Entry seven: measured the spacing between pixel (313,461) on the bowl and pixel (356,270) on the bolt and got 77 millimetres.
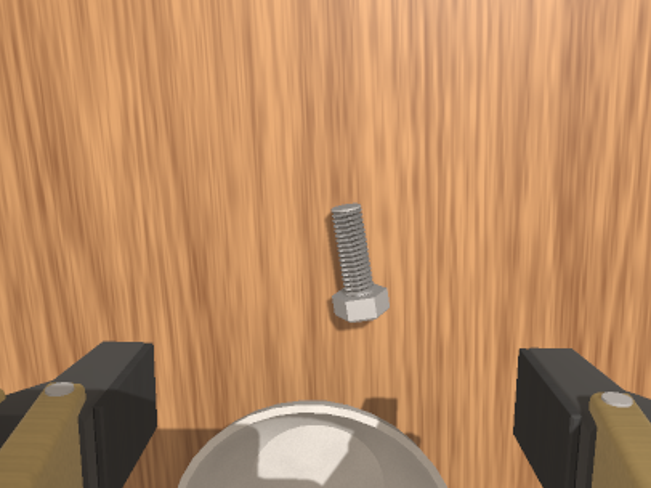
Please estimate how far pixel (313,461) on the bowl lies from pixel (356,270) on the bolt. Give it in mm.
77 mm
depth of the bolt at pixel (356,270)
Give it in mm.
Approx. 203 mm
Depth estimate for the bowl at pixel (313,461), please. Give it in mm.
Approx. 230 mm
